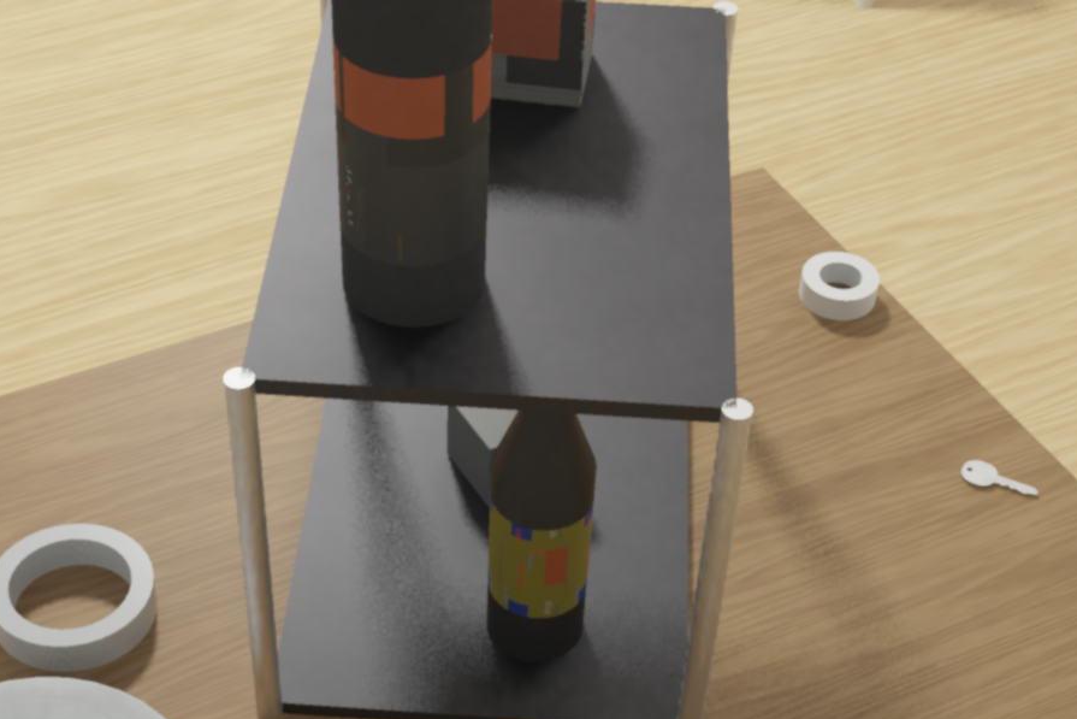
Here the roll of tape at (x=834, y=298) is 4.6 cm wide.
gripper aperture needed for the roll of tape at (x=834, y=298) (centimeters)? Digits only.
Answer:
4.6
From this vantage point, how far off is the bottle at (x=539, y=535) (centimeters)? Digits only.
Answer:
93.8
